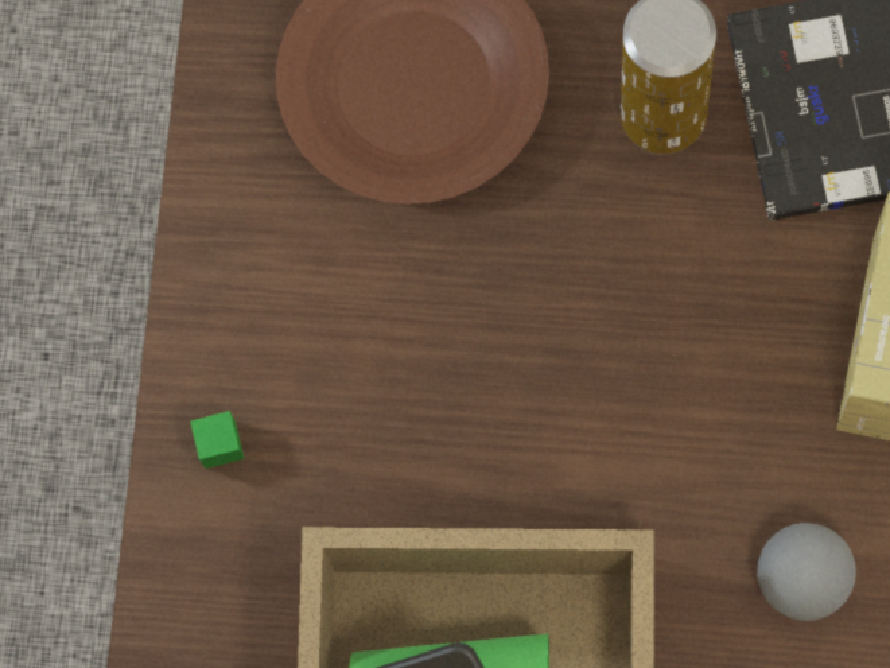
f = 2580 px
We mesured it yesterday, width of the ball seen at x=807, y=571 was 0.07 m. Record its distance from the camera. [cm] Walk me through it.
True span ~ 7.0 cm (your figure)
Edge pixels: (772, 537), (840, 605)
Apparent span = sqrt((840 - 772)**2 + (605 - 537)**2) = 96 px
Distance = focal length * true span / apparent span = 2580 * 7.0 / 96 = 188.1 cm
